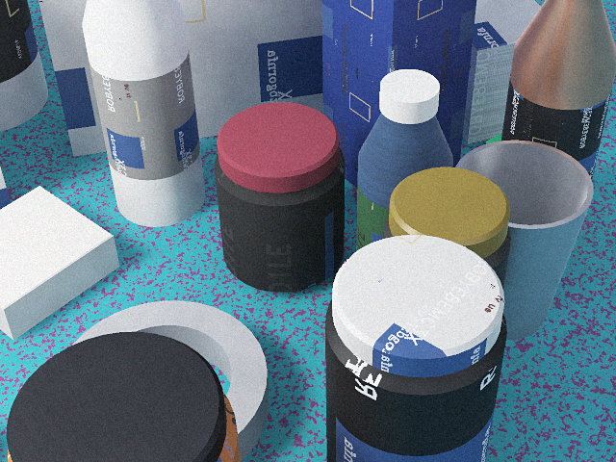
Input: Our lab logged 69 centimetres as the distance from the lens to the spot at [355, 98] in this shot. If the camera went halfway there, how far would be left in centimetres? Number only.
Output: 34.5
